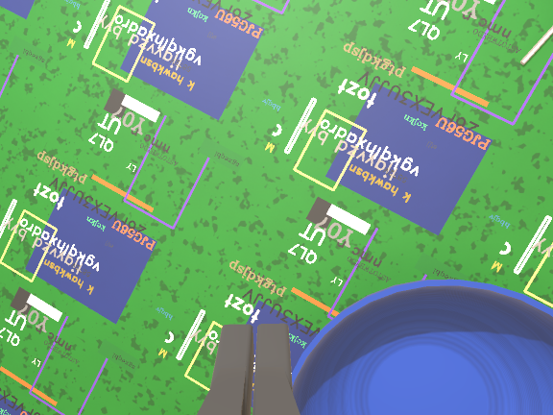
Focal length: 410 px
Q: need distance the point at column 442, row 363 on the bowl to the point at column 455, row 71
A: 177 millimetres
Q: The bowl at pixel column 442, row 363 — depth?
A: 254 millimetres
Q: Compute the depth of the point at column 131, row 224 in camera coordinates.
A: 281 millimetres
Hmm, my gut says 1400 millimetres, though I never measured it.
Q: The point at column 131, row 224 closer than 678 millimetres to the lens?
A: yes
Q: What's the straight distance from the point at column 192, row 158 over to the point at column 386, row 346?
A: 171 millimetres
